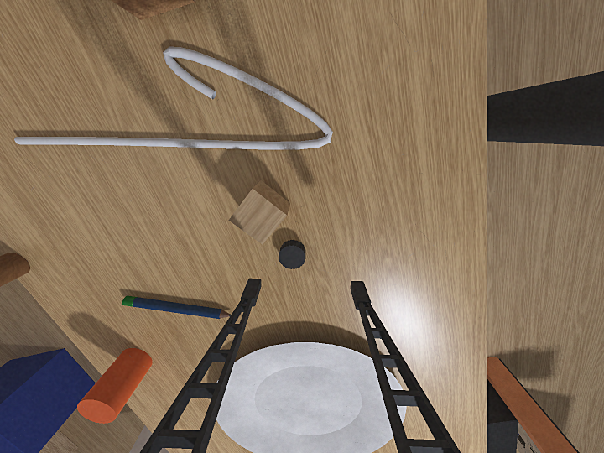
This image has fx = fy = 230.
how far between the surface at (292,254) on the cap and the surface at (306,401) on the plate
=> Approximately 23.5 centimetres.
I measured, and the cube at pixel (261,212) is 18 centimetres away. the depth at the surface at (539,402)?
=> Approximately 154.9 centimetres.
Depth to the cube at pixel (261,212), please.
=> 18 centimetres.
